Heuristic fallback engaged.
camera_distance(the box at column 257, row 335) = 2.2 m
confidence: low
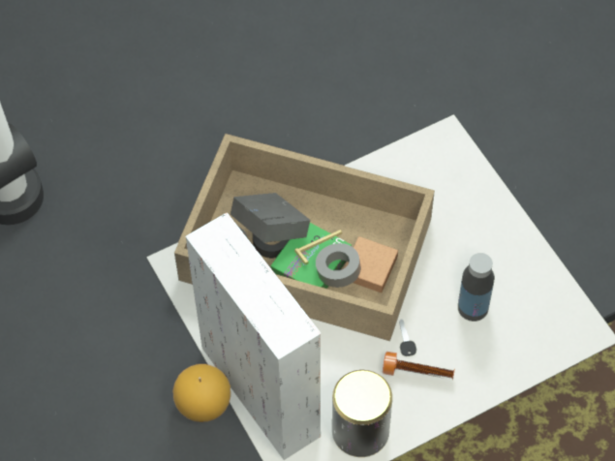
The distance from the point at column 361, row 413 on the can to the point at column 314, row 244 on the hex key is 0.3 m.
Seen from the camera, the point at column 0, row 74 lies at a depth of 2.3 m.
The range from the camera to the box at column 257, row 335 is 1.8 m.
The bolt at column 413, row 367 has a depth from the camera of 2 m.
